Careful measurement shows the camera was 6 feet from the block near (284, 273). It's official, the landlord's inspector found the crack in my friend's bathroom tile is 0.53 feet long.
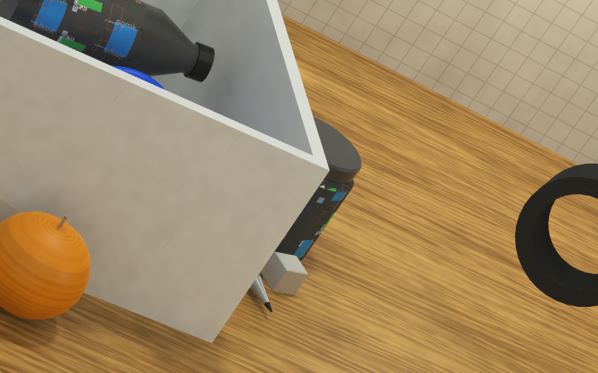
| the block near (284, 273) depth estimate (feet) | 6 |
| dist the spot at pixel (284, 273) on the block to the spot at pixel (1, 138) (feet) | 1.1 |
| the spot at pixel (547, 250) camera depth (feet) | 5.9 |
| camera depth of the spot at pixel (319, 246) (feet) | 6.4 |
